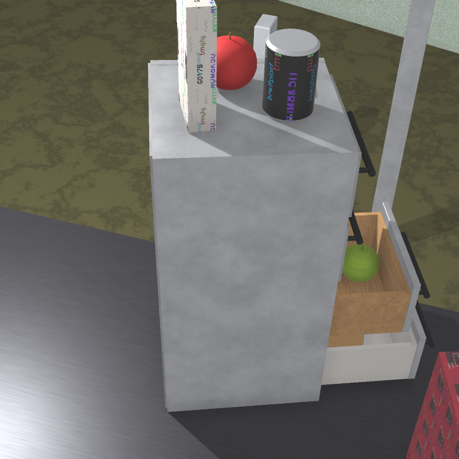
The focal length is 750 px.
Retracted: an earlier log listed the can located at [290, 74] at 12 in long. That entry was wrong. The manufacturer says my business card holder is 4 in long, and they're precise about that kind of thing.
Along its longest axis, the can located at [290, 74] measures 5 in.
